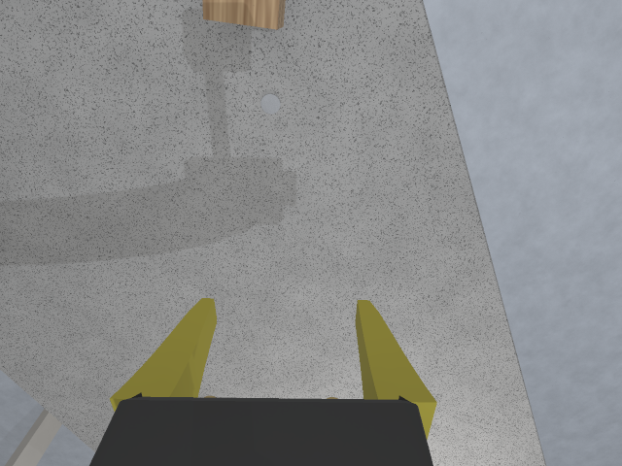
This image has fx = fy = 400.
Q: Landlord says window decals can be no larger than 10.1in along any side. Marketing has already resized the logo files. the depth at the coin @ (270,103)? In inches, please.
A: Approximately 14.8in.
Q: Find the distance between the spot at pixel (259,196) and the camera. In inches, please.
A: Approximately 16.8in.
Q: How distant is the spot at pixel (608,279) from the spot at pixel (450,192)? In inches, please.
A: Approximately 45.2in.
